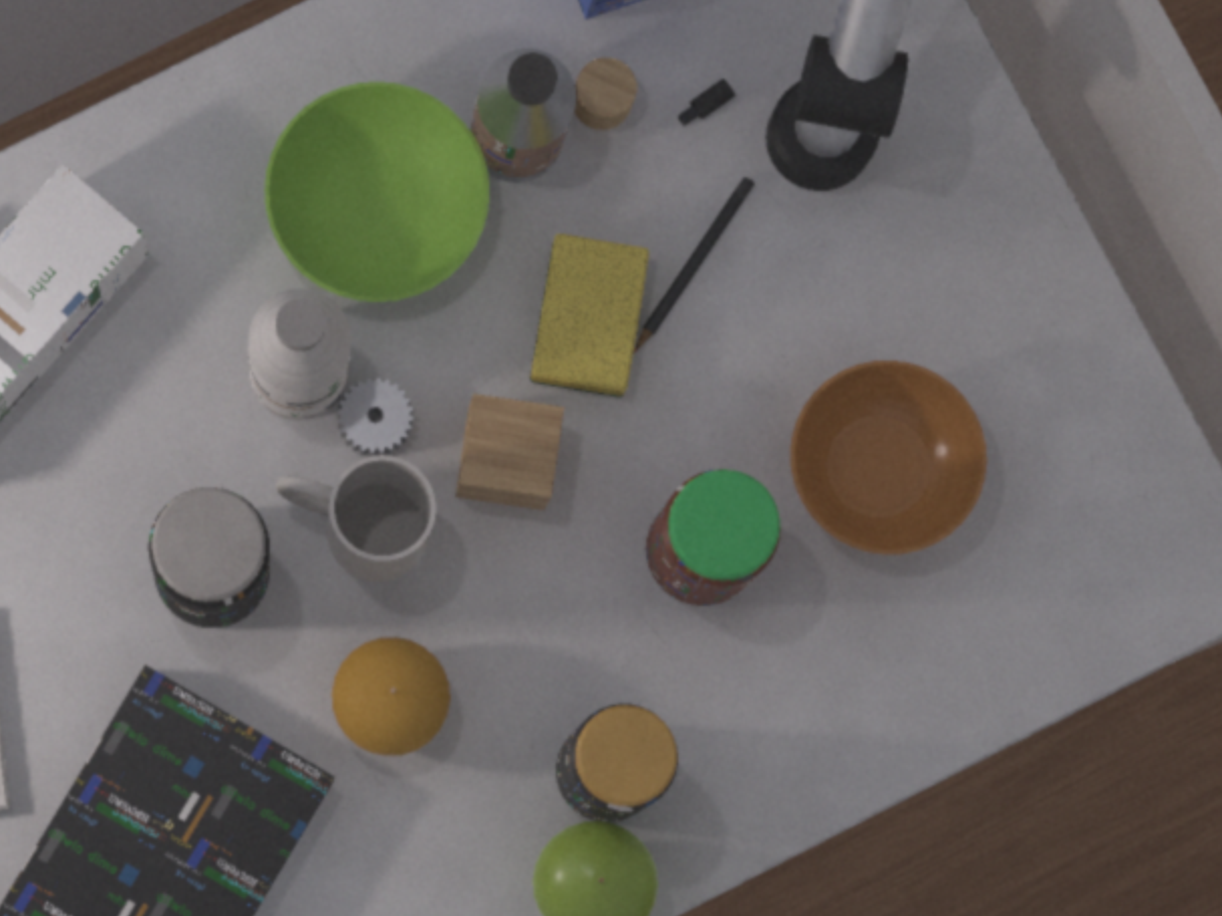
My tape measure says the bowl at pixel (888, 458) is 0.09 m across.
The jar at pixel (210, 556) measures 0.05 m across.
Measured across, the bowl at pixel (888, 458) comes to 0.09 m.
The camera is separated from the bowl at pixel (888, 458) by 1.69 m.
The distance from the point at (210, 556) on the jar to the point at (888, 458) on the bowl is 0.34 m.
